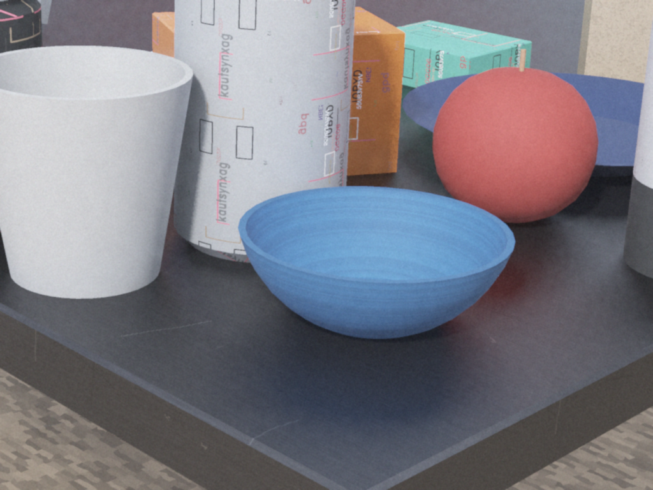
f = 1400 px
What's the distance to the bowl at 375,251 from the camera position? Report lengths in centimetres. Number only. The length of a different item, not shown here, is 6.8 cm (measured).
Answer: 60.1
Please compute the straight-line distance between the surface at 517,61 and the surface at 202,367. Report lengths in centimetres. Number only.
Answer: 47.4
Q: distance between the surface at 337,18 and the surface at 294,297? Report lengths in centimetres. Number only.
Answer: 13.1
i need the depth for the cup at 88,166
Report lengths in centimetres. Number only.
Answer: 54.2
